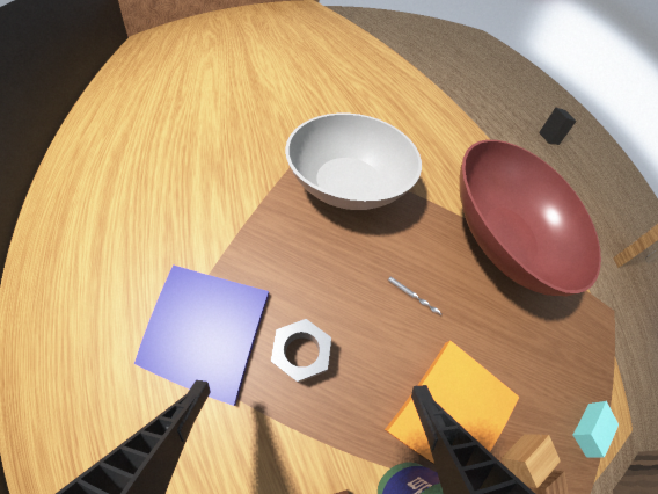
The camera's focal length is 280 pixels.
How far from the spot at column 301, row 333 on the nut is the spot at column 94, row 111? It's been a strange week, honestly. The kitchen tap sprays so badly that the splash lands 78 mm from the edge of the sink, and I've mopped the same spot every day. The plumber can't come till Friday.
The 3D distance between the spot at column 301, row 333 on the nut and the spot at column 94, row 111 comes to 594 mm.
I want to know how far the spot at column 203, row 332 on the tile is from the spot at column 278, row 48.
Between the spot at column 203, row 332 on the tile and the spot at column 278, row 48, the distance is 576 mm.
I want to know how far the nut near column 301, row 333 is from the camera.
The distance between the lens and the nut near column 301, row 333 is 190 mm.
